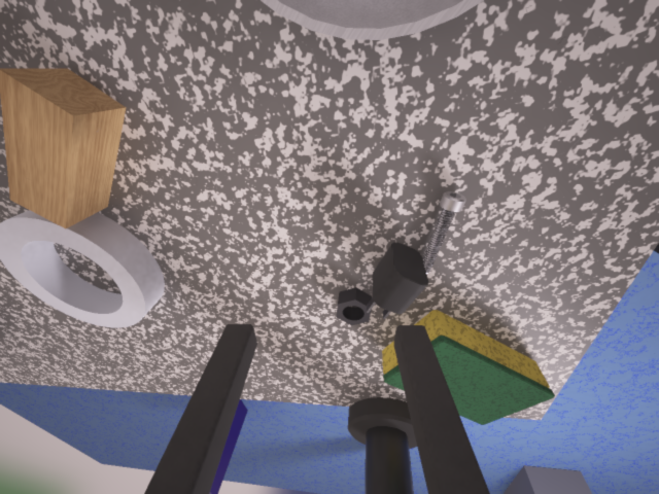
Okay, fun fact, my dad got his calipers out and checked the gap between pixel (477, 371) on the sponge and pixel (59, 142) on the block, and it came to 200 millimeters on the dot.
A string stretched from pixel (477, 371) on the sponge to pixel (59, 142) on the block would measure 200 millimeters.
